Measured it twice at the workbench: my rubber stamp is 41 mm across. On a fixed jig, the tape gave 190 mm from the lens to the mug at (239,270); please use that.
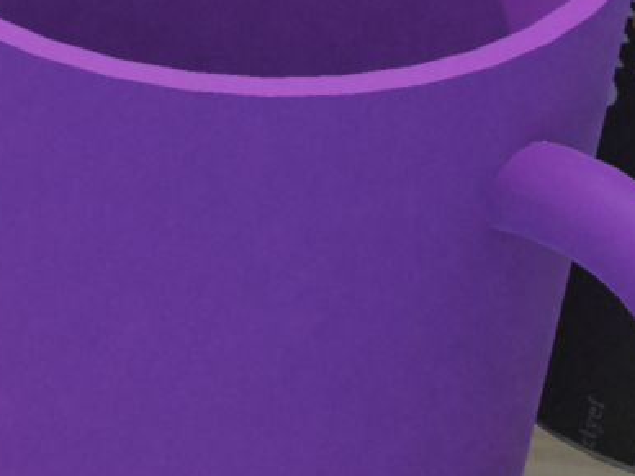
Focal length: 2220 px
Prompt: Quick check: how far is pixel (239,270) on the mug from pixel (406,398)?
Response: Approximately 25 mm

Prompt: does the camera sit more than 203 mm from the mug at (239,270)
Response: No

